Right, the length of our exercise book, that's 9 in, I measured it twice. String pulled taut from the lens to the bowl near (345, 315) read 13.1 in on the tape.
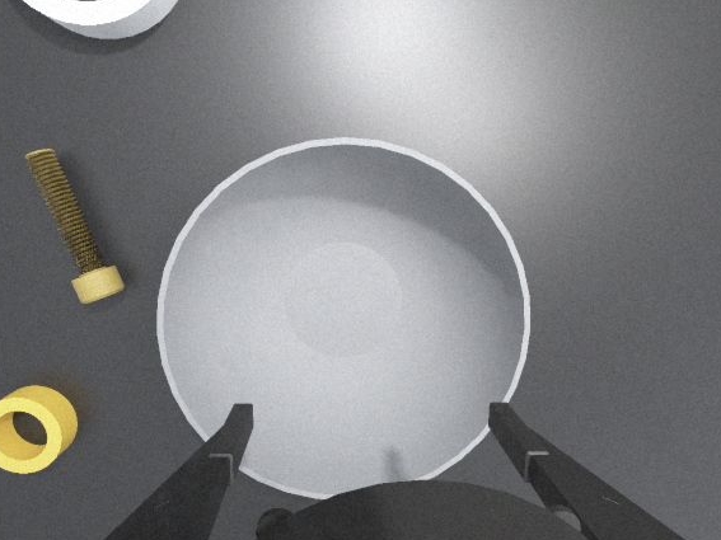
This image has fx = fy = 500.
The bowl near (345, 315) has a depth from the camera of 13.1 in.
